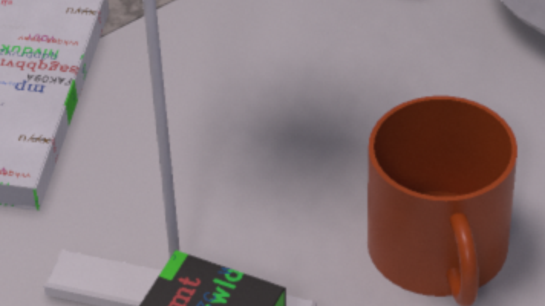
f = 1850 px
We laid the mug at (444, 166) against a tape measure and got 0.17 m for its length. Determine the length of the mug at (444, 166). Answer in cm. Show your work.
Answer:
True size ≈ 17.0 cm, as given
So the length is 17.0 cm.
